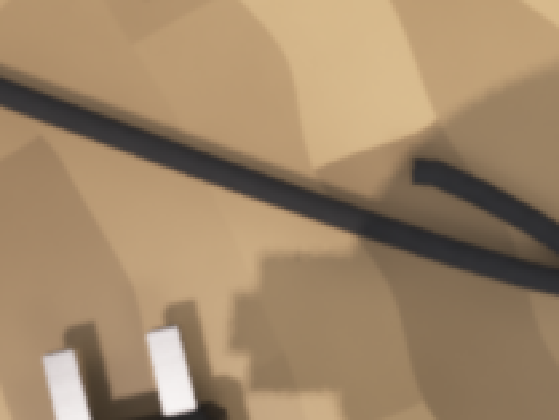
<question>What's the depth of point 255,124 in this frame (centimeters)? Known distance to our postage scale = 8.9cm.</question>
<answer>19.8 centimeters.</answer>
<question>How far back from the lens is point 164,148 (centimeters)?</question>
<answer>19.5 centimeters.</answer>
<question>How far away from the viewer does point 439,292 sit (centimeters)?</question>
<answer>19.5 centimeters.</answer>
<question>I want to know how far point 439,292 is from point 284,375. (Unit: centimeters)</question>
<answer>3.9 centimeters.</answer>
